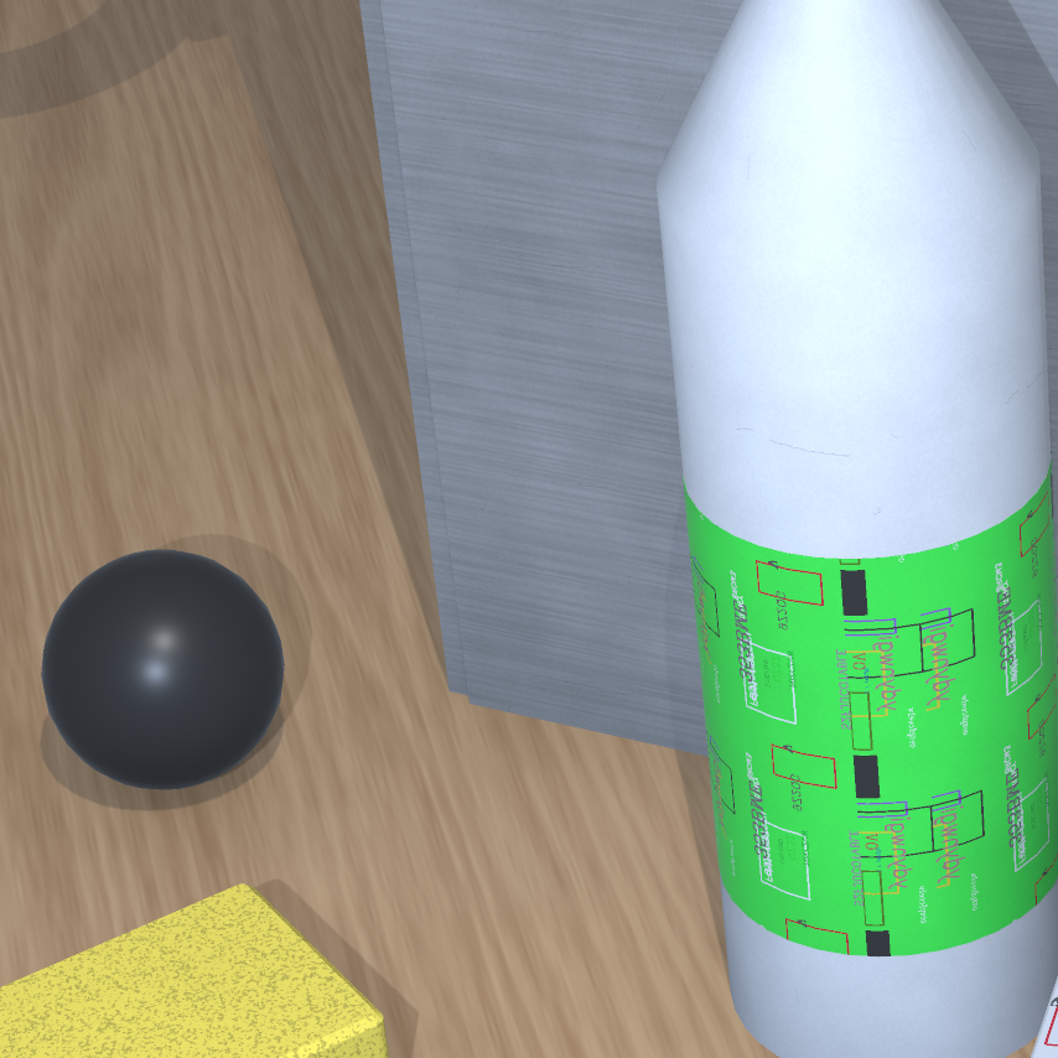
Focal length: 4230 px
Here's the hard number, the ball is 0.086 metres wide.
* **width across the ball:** 0.086 metres
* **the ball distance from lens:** 1.498 metres
